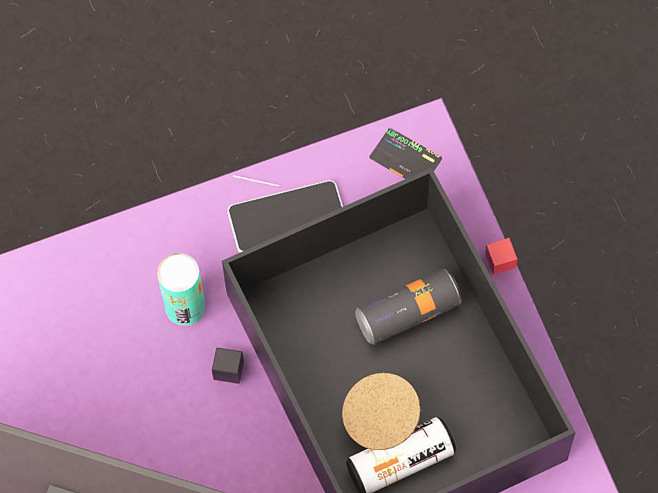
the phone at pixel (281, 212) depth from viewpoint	3.08 meters
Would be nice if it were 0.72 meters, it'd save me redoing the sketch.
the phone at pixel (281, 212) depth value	3.08 meters
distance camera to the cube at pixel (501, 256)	3.02 meters
